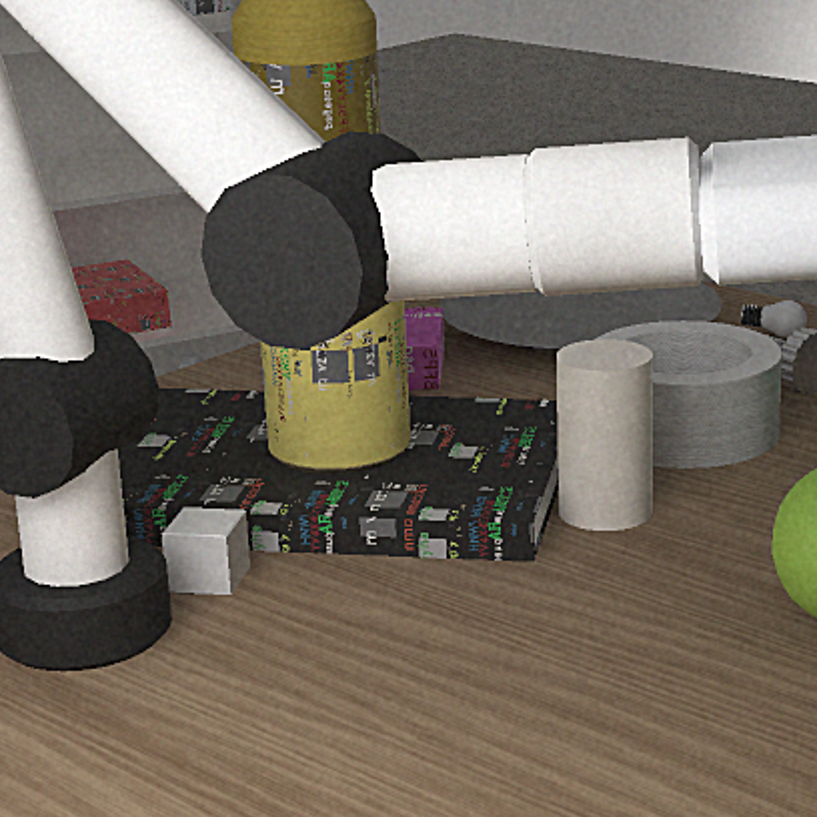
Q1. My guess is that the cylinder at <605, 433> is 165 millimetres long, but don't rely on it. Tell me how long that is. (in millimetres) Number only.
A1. 95

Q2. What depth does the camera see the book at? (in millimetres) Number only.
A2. 975

